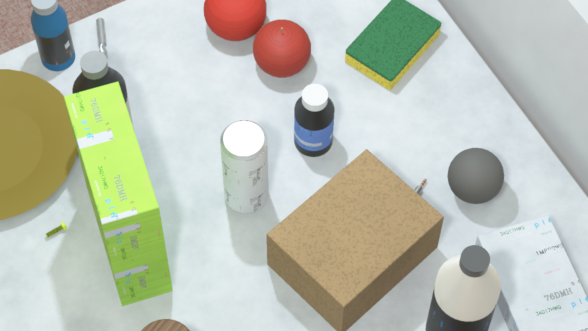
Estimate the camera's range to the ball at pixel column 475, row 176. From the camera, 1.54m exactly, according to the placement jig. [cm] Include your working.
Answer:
Depth = 154.0 cm, as given
No estimate is needed, so the answer is 154.0 cm.
